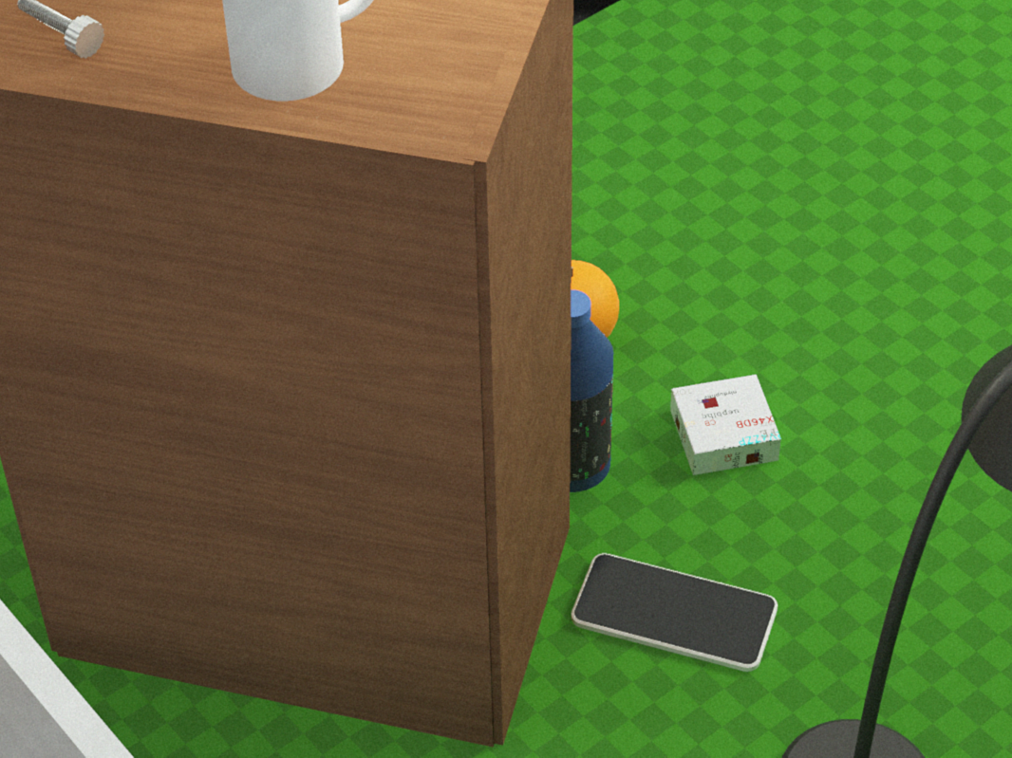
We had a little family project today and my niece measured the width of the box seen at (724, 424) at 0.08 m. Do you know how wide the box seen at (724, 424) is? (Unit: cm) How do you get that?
Physical span ≈ 8.0 cm (your figure)
So the width is 8.0 cm.
